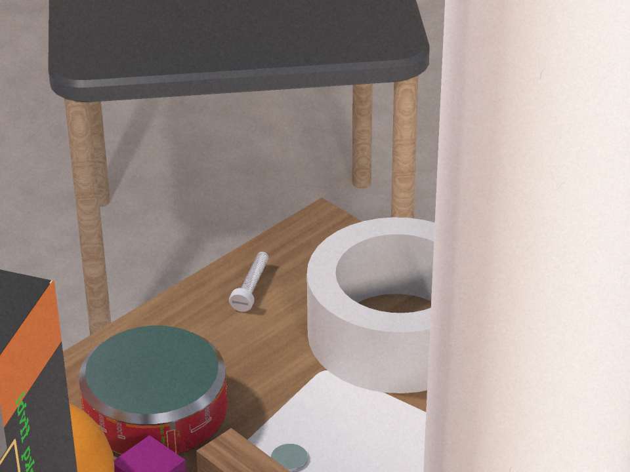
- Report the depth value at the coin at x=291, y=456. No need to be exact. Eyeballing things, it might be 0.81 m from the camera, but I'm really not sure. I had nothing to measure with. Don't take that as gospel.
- 1.06 m.
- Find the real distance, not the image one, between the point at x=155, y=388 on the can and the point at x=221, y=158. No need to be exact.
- 1.72 m.
